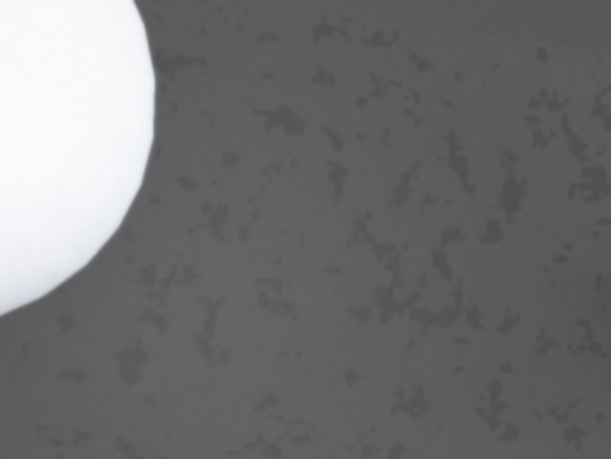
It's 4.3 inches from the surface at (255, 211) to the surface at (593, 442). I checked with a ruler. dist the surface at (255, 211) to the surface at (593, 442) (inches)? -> 4.3 inches.
